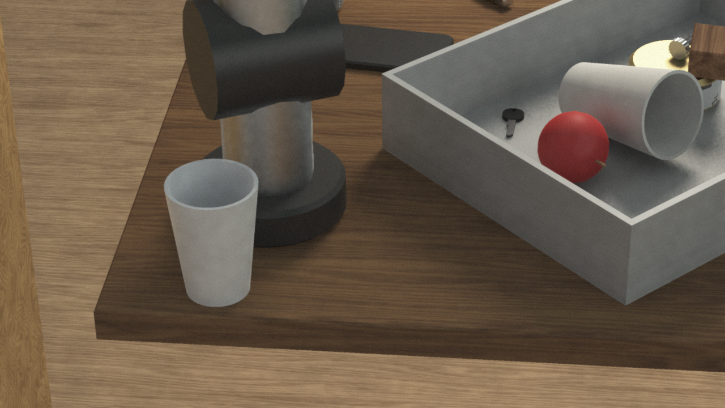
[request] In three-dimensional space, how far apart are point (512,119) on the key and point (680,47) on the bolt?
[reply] Going straight from point (512,119) on the key to point (680,47) on the bolt covers 0.17 m.
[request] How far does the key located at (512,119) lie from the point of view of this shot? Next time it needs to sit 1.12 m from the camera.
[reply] The camera sees the key located at (512,119) at a depth of 1.72 m.
